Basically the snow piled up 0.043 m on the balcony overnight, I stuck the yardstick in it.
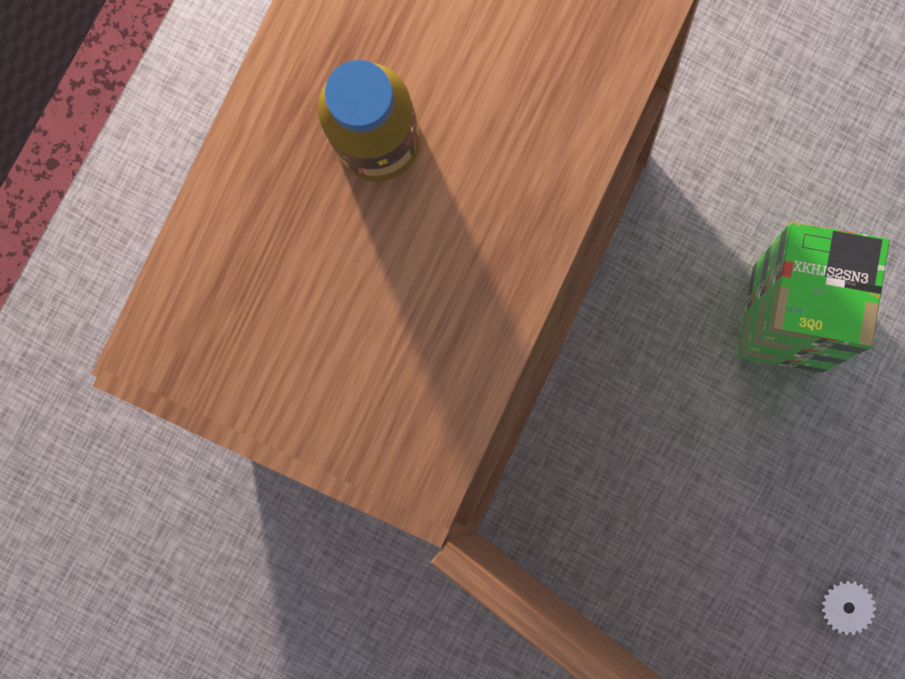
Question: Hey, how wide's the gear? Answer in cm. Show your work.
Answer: Distance from the camera ≈ 131.2 cm
Endpoints: (821, 607), (873, 607)
Size in the image = 873 - 821 = 52 px
Focal length ≈ 1760 px
Real size = distance from the camera · size in the image / focal length = 131.2 · 52 / 1760 = 3.9 cm
